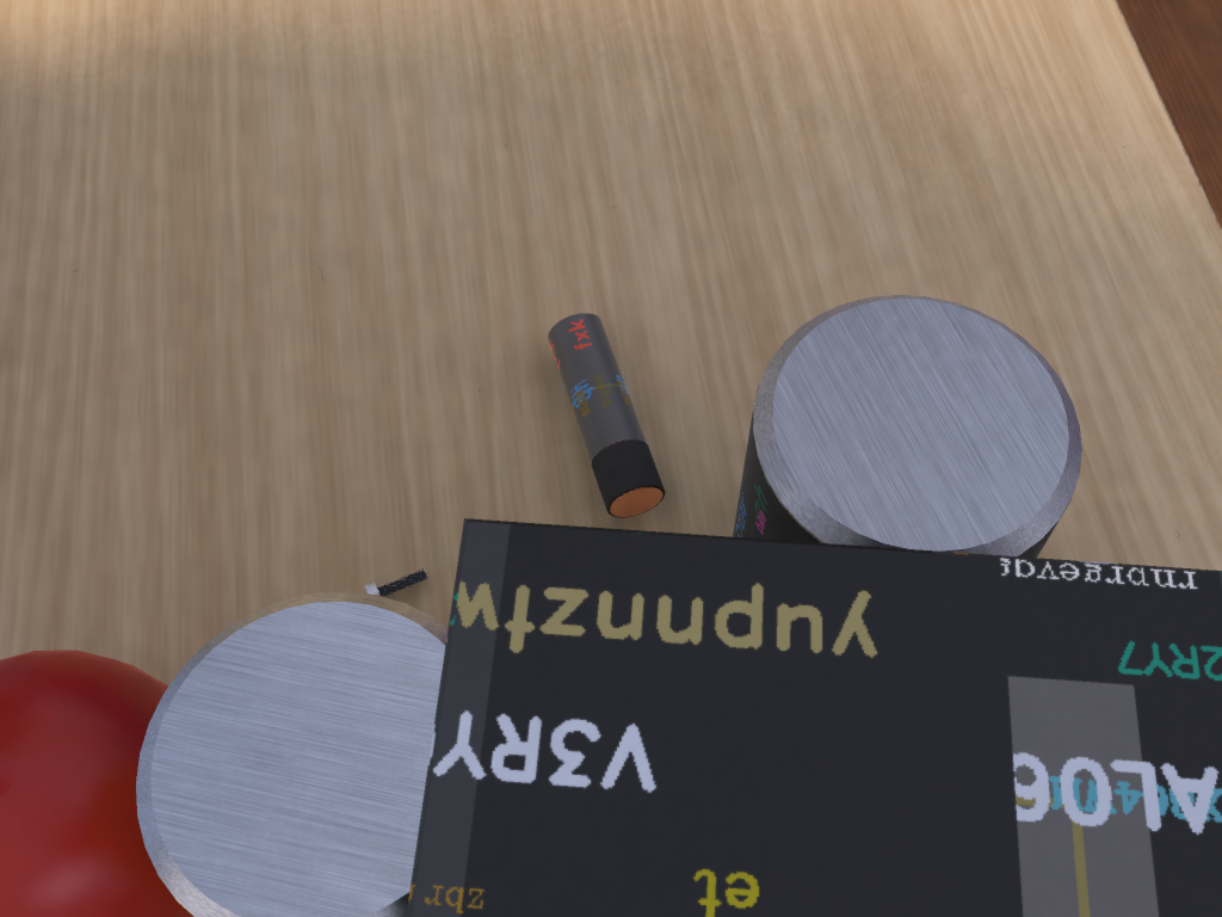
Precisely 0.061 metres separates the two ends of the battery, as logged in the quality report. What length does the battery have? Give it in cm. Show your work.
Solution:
Actual span = 6.1 cm (given)
No estimate is needed, so the answer is 6.1 cm.
